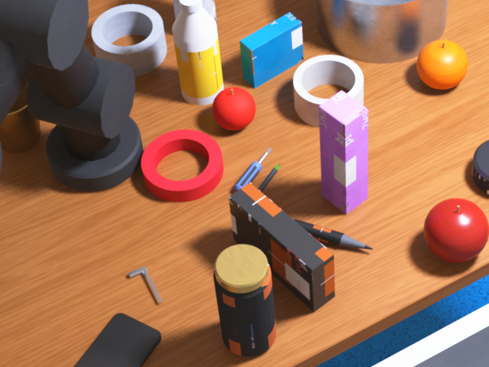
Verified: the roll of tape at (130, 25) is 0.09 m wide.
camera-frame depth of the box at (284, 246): 1.33 m
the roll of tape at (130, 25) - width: 0.09 m
